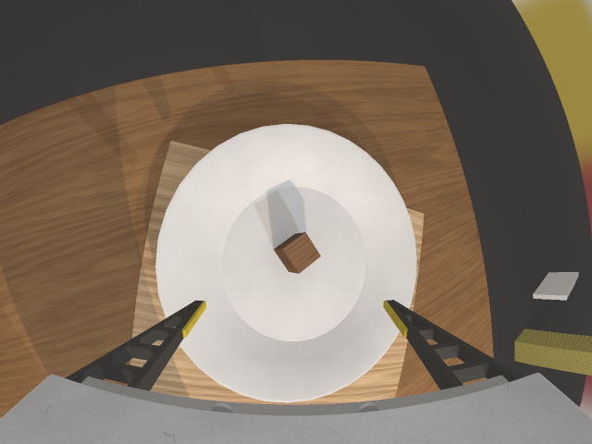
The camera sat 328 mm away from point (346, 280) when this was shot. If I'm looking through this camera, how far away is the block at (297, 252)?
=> 278 mm from the camera.
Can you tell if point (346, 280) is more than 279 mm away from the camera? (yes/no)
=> Yes
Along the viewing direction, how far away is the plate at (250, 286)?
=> The depth is 286 mm.
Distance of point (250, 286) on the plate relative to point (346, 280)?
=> Straight line: 111 mm.
